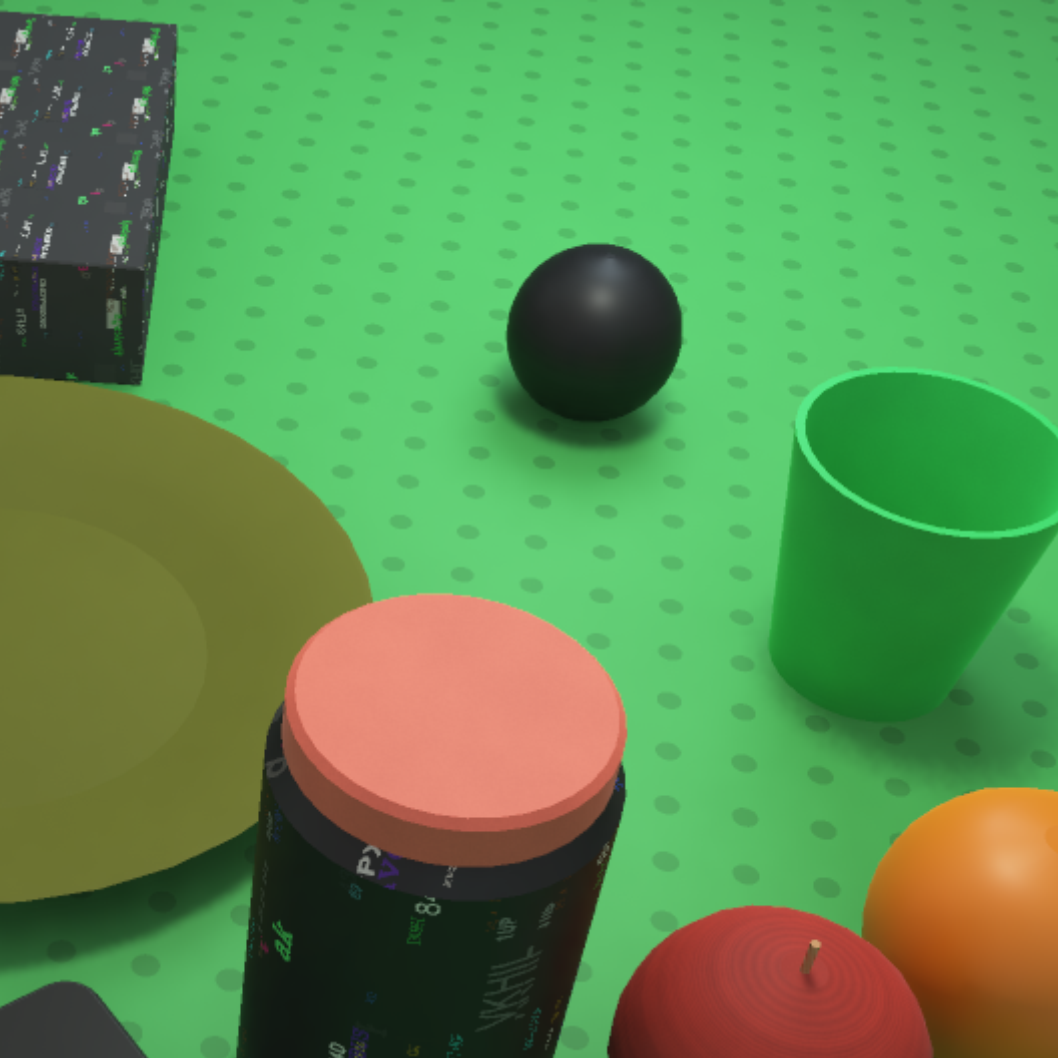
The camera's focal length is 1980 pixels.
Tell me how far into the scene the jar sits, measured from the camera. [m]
0.422 m

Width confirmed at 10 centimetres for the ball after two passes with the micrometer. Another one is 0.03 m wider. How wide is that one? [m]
0.13 m

